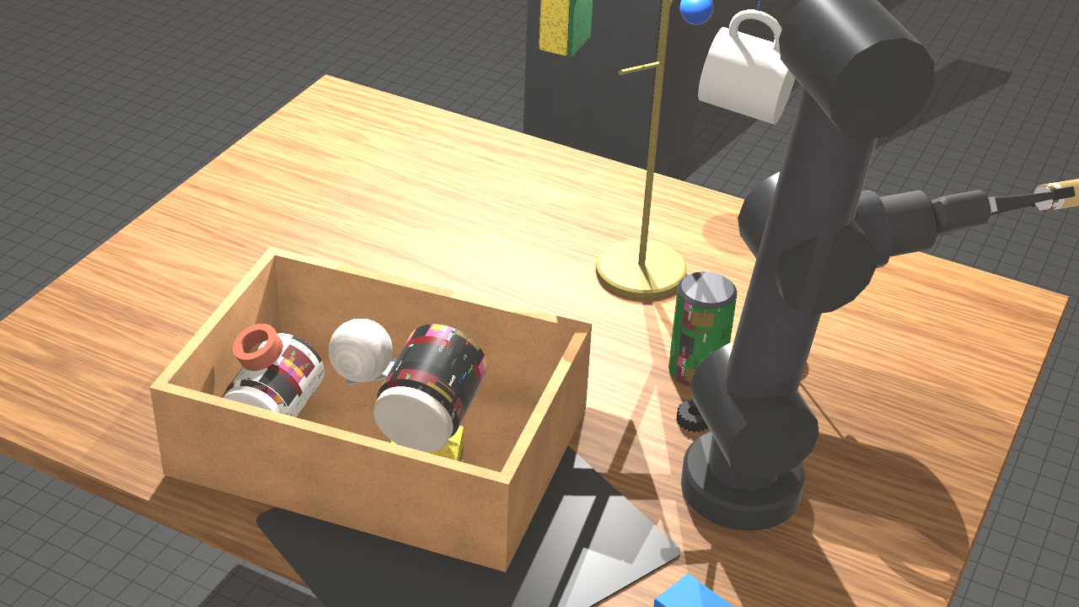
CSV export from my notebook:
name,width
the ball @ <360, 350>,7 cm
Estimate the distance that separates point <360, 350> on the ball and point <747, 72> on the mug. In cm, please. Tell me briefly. 55 cm
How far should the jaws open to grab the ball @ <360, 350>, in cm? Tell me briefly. The answer is 7 cm.
